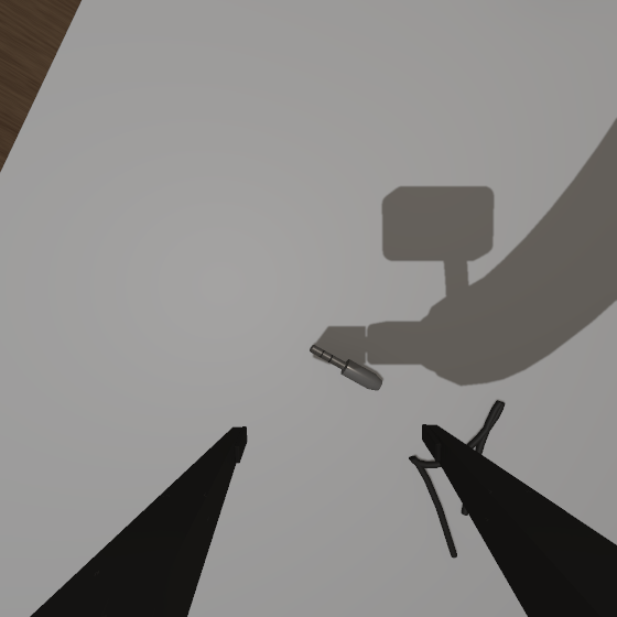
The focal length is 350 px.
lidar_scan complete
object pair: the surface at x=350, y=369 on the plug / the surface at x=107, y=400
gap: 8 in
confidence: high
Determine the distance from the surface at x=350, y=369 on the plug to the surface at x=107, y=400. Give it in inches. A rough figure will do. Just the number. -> 8
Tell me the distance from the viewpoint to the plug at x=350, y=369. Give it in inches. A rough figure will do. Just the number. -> 11
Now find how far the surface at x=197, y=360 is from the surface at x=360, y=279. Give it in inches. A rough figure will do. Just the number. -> 6
